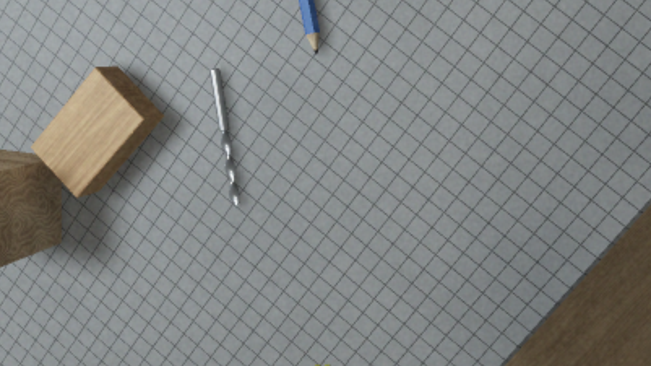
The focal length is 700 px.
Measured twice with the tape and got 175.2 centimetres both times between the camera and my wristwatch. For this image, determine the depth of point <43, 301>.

44.5 centimetres.

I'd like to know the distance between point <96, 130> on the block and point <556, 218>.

24.4 centimetres.

